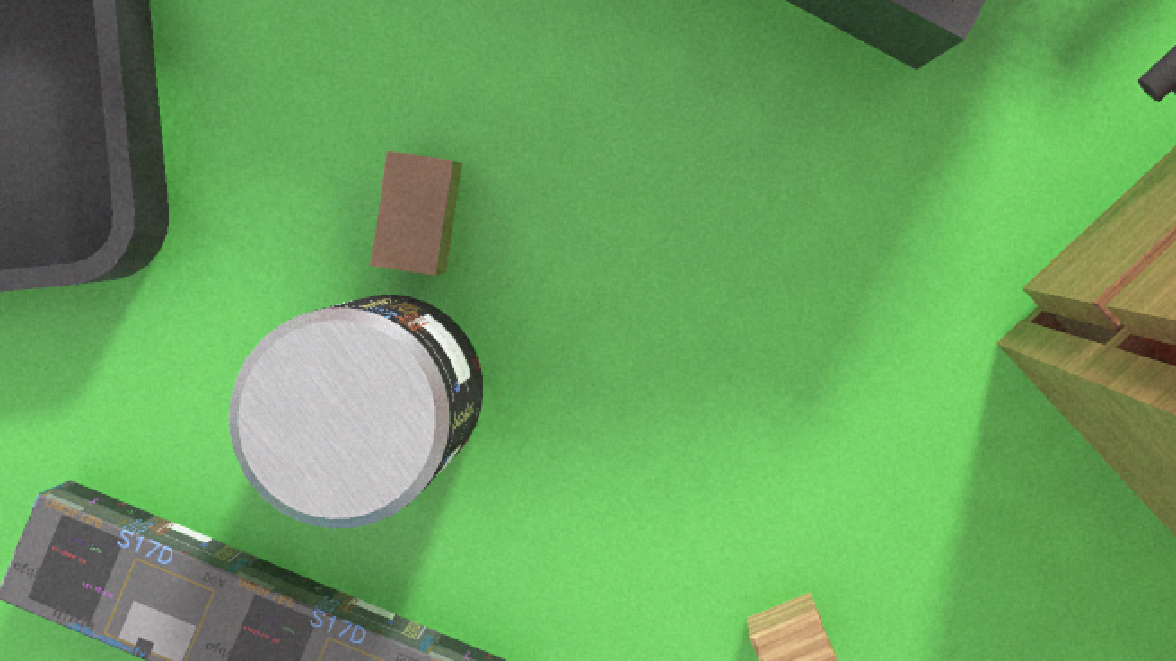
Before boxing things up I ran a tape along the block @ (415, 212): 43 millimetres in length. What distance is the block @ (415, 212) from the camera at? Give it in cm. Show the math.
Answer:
True size = 4.3 cm, as given
Edges: (407, 269), (424, 157)
Size in pixels = sqrt((424 - 407)**2 + (269 - 157)**2) = 113 px
Focal length ~ 1780 px
Depth = focal length * true size / size in pixels = 1780 * 4.3 / 113 = 67.7 cm
